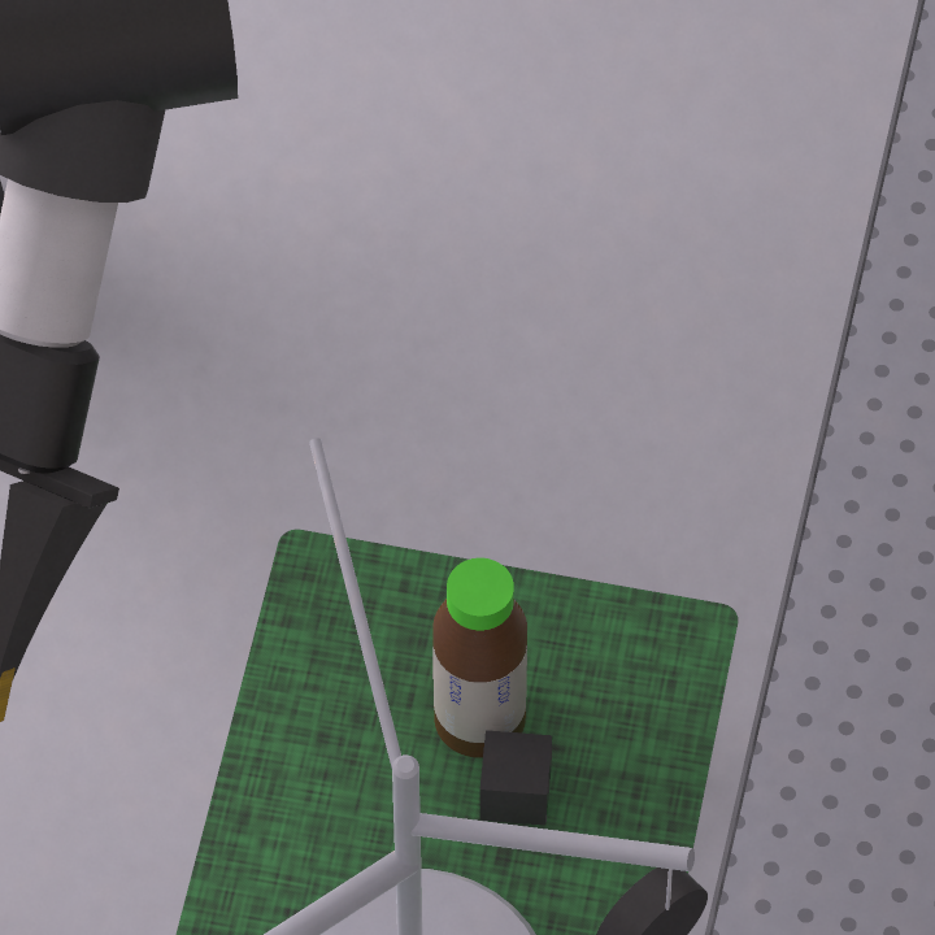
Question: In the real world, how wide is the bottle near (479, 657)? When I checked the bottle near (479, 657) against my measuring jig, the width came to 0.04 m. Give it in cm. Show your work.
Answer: Actual span = 4.0 cm (given)
Answer: 4.0 cm
